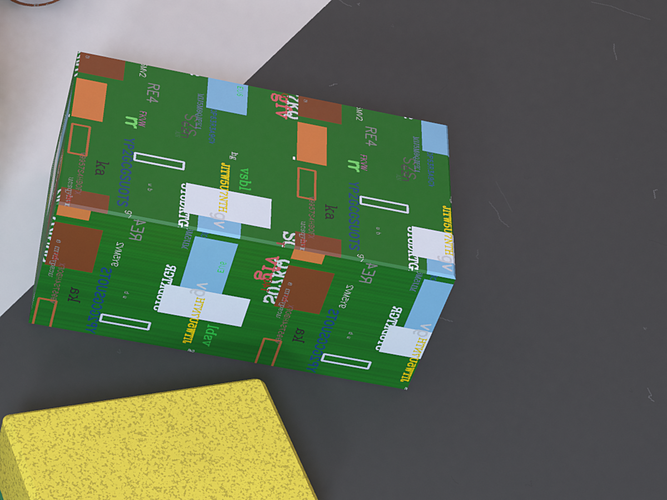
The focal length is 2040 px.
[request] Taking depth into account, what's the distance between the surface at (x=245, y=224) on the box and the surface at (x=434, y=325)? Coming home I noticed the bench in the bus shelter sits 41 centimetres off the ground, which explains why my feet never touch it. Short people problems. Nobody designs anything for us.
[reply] ~7.6 centimetres.
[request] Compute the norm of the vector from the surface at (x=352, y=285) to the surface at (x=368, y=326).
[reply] ~2.1 centimetres.
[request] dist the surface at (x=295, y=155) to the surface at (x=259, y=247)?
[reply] ~4.6 centimetres.
